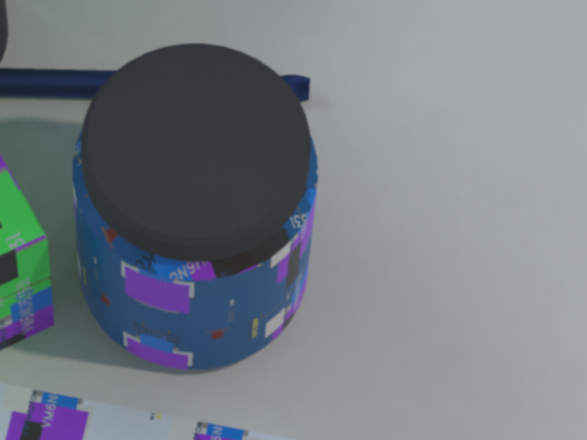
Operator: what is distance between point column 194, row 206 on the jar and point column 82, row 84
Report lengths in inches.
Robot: 5in
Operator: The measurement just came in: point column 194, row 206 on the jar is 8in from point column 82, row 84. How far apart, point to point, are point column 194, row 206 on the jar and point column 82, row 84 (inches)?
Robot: 8in
